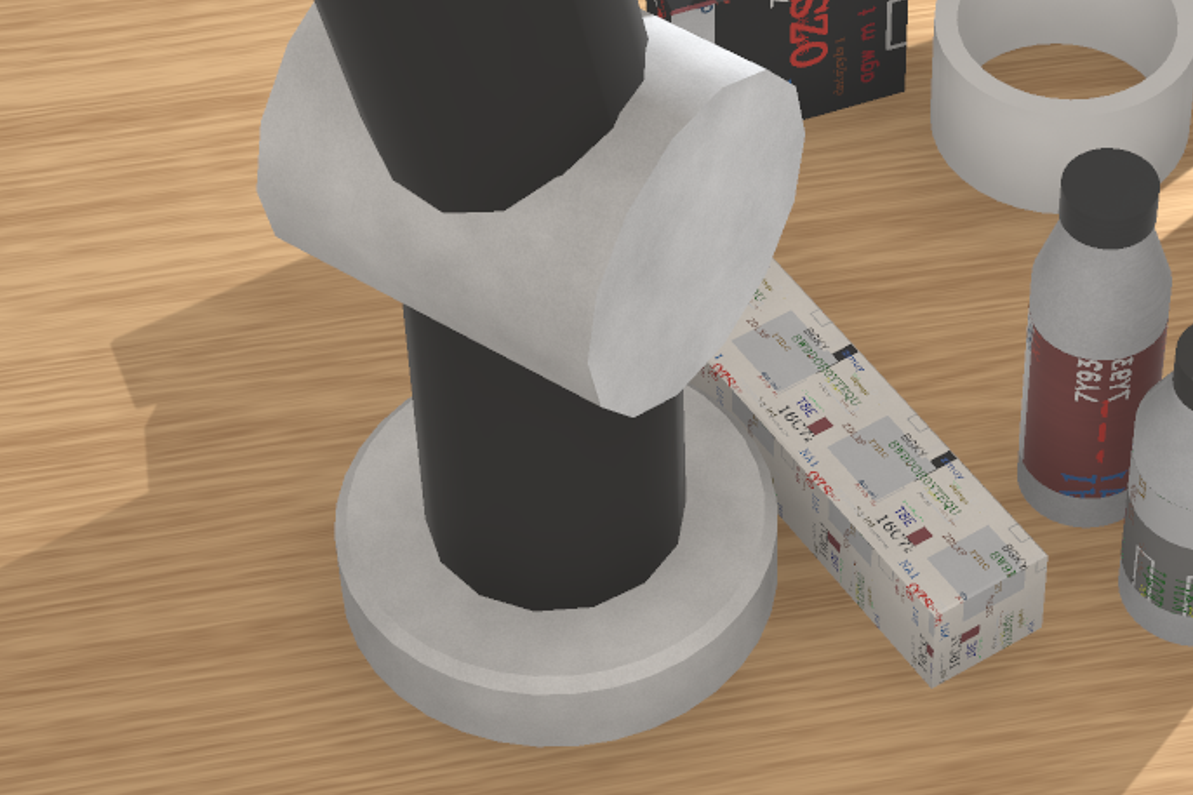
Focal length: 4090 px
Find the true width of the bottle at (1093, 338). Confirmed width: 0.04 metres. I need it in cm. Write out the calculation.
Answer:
True span ≈ 4.0 cm, as given
So the width is 4.0 cm.
